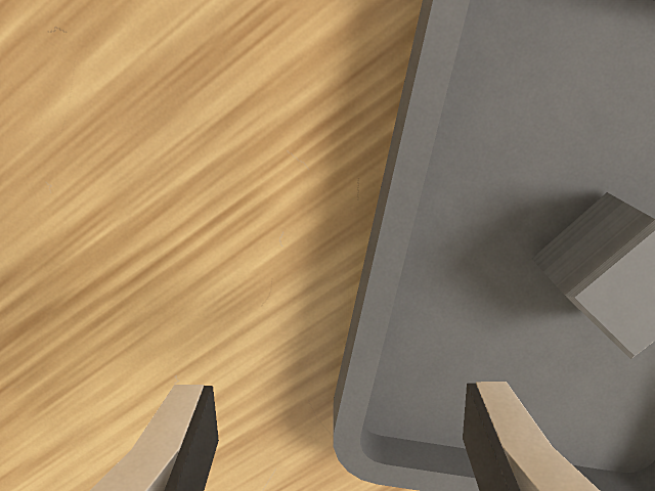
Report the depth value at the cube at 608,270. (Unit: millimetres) 118 millimeters, roughly.
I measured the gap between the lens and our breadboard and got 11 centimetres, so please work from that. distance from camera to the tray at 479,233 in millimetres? 140 millimeters, roughly.
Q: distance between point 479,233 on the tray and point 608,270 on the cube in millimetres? I'd say 32 millimeters.
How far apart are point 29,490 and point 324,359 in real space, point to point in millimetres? That's roughly 105 millimeters.
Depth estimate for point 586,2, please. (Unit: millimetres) I'd say 121 millimeters.
